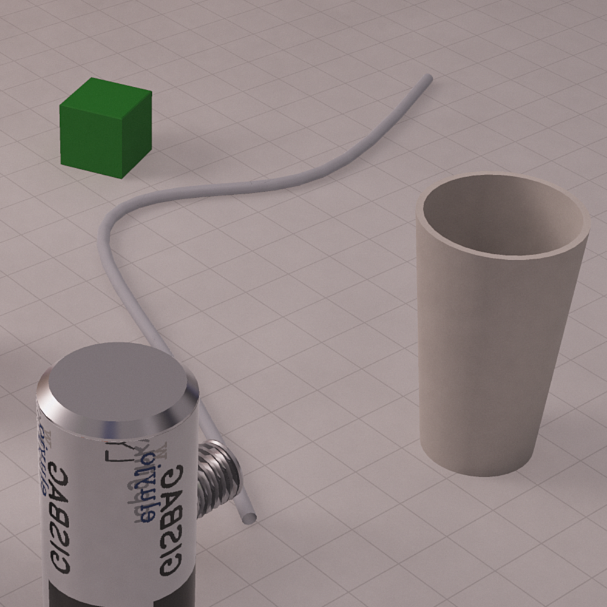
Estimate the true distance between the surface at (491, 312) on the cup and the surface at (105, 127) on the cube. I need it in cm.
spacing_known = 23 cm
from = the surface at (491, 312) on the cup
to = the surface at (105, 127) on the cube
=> 23 cm, as you mentioned.
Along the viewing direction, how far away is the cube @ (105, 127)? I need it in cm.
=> 75.6 cm.
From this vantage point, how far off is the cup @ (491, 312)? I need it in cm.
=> Depth: 58 cm.
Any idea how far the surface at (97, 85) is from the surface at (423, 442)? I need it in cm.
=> Straight line: 22.7 cm.
